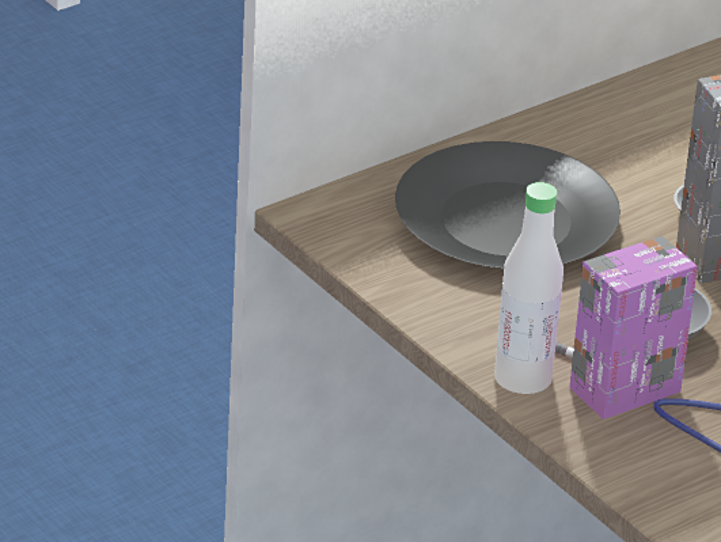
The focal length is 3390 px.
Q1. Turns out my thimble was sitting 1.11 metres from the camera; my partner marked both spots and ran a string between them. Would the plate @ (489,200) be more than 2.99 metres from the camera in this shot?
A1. Yes

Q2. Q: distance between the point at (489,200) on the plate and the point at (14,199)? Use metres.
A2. 1.72 metres

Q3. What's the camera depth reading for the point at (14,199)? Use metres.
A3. 5.33 metres

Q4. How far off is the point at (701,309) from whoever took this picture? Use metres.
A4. 3.58 metres

